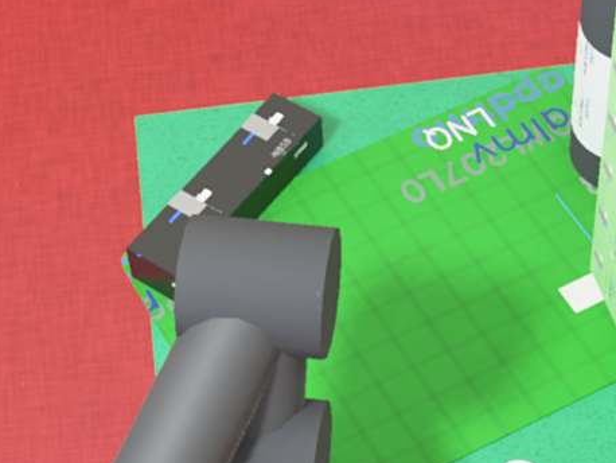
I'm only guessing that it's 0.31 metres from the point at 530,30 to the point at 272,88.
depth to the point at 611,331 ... 1.53 metres
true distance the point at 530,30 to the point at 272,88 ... 0.38 metres
